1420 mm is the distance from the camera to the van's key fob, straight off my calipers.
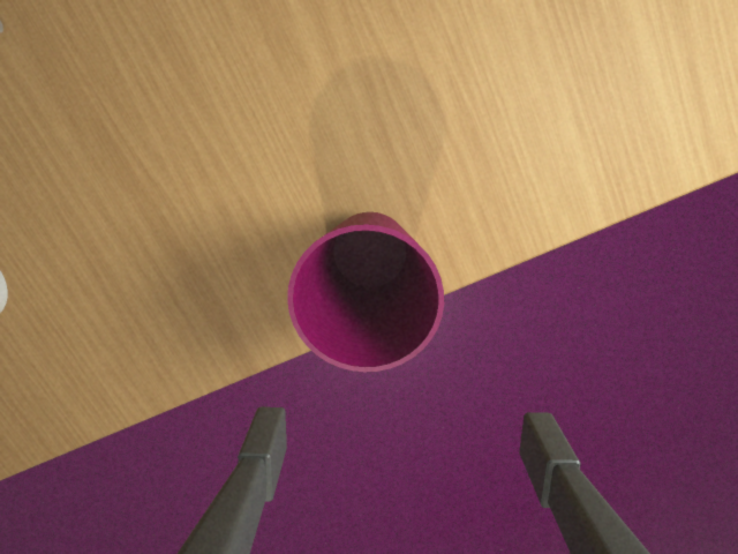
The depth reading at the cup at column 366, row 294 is 366 mm.
